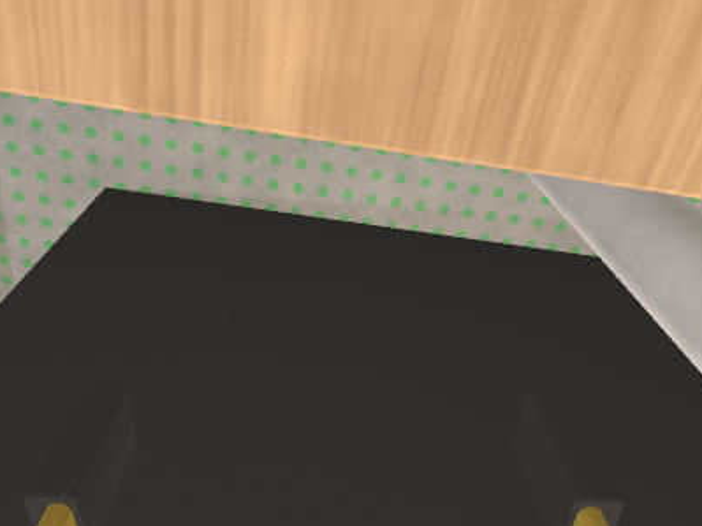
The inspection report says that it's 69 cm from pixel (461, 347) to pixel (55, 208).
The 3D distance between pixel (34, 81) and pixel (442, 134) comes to 13 cm.
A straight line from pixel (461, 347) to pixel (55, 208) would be 69 cm long.
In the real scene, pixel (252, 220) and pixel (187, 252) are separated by 15 cm, point to point.
